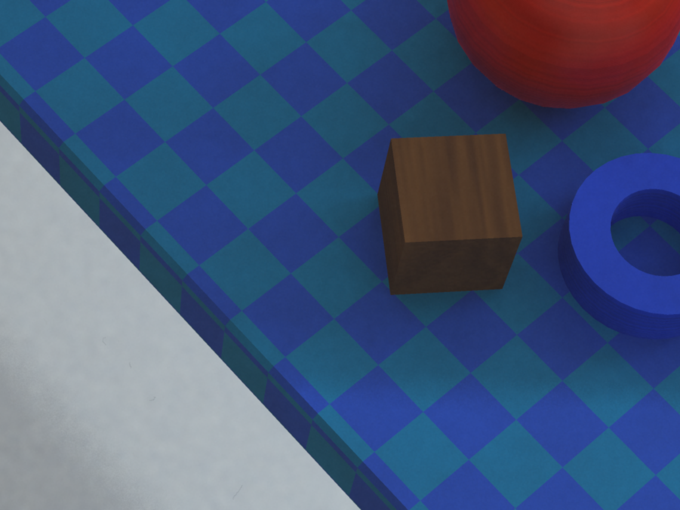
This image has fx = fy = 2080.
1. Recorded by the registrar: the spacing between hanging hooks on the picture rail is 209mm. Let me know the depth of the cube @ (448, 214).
It's roughly 648mm from the lens.
